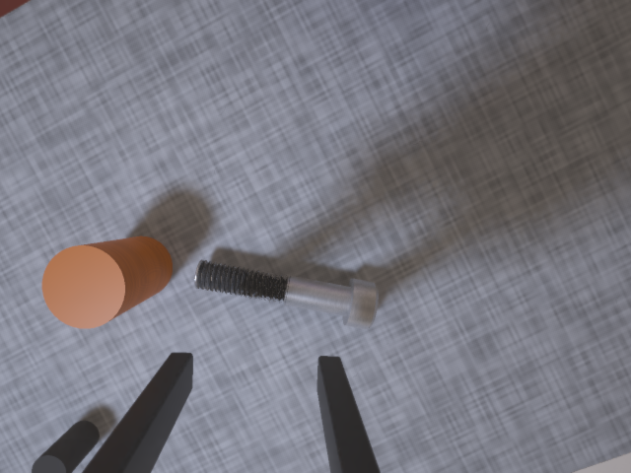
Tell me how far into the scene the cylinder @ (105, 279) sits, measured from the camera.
14.6cm.

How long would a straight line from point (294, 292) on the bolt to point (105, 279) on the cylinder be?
8.7cm.

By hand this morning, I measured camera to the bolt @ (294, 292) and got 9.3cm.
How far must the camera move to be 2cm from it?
7.3cm.

